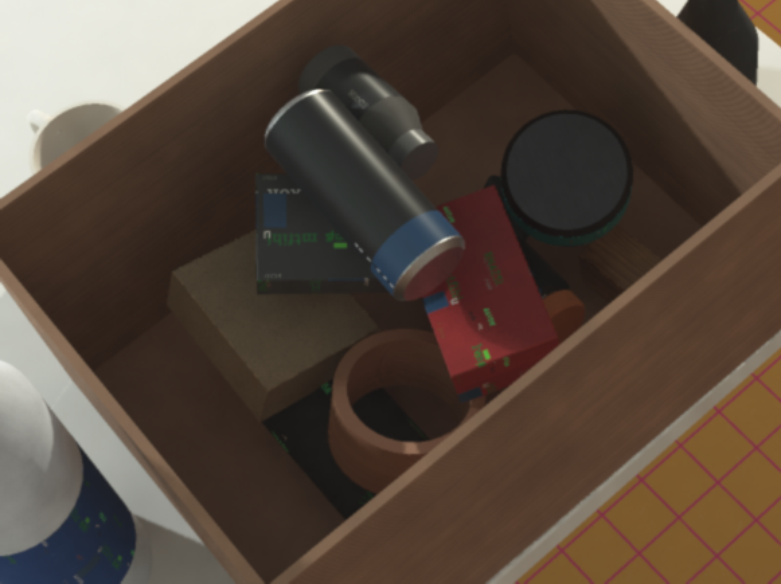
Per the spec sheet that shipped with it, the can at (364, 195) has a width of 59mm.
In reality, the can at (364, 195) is 59mm wide.
